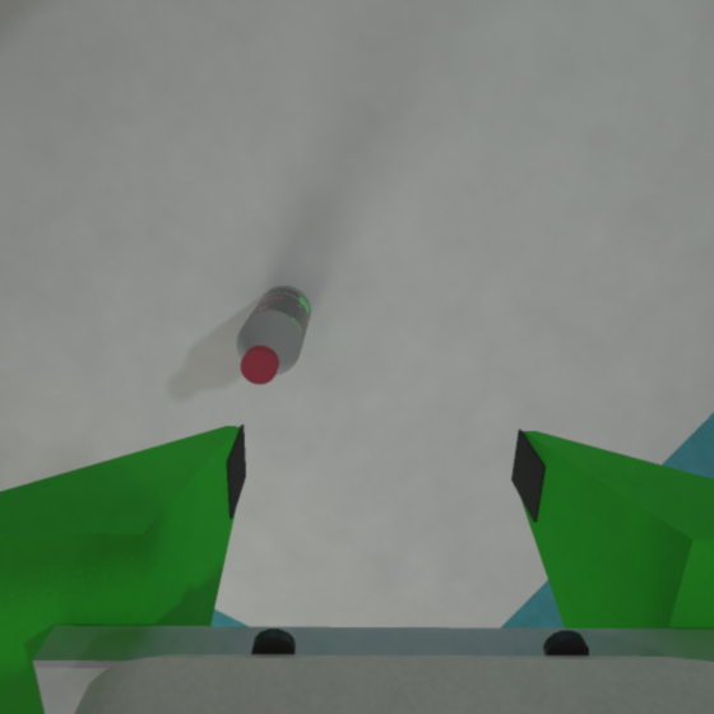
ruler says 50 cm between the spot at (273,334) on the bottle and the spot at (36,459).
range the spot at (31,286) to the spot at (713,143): 89.7 cm
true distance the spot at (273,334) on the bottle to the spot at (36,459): 50 cm
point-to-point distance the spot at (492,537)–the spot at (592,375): 30.2 cm
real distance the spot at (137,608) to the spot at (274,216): 65.8 cm
